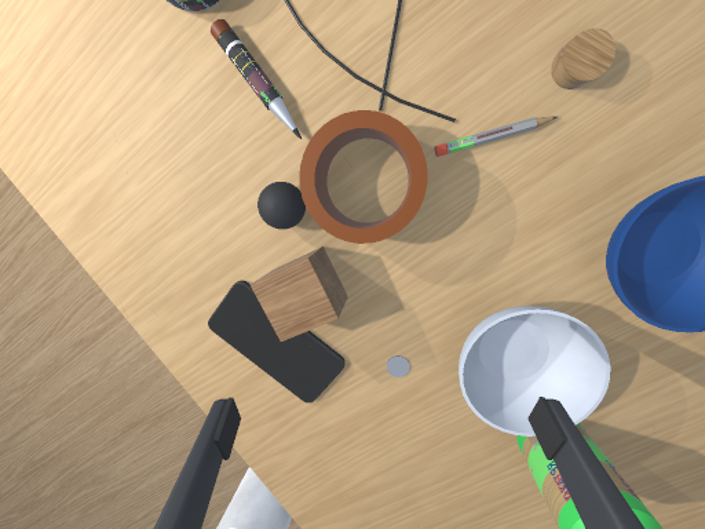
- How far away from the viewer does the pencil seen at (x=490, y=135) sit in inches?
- Somewhere near 10.4 inches.
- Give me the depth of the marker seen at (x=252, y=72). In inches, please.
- It's about 10.6 inches away.
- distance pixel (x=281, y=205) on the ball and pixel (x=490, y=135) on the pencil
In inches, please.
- Close to 7.3 inches.
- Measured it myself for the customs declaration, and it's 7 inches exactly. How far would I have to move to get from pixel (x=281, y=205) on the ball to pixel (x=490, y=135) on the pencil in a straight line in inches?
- According to the information above, 7 inches.
